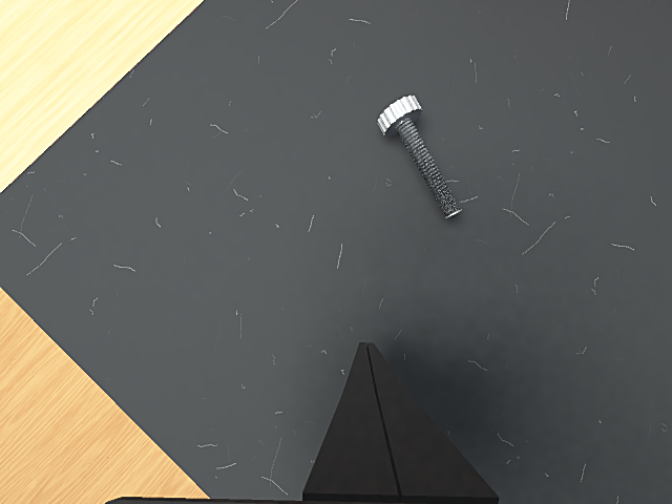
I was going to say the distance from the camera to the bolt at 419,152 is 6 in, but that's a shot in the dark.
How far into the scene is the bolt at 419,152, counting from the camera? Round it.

Approximately 5 in.

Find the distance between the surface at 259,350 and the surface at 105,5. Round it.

Approximately 7 in.

